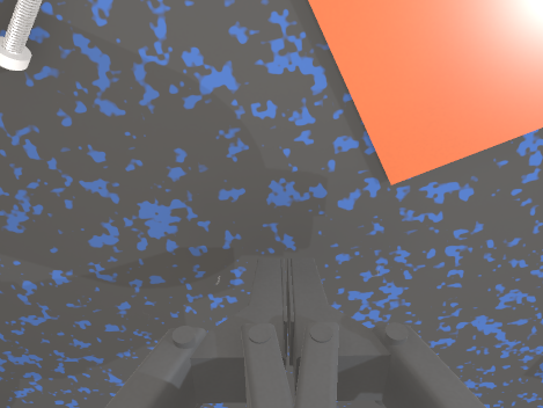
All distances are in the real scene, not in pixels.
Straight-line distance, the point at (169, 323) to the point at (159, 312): 6 mm.
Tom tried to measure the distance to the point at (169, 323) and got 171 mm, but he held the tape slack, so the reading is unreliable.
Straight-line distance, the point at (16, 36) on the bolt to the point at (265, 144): 57 mm.
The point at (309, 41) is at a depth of 109 mm.
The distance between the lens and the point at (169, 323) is 162 mm.
